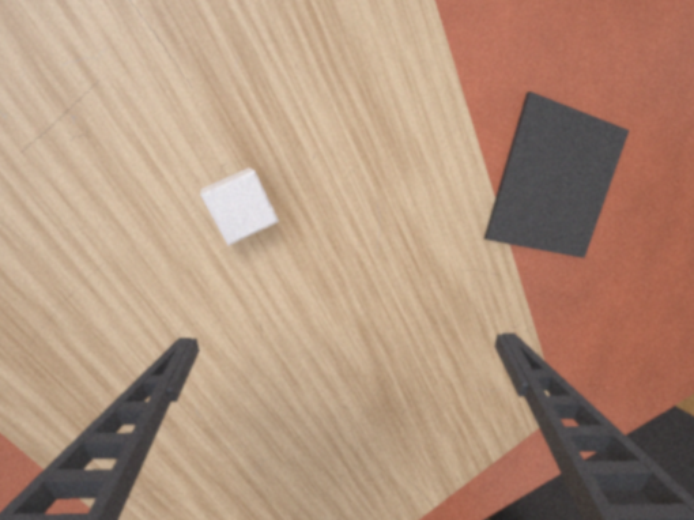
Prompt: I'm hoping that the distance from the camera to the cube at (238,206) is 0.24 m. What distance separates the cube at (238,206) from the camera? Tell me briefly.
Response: Seen from the camera, the cube at (238,206) lies at a depth of 0.202 m.

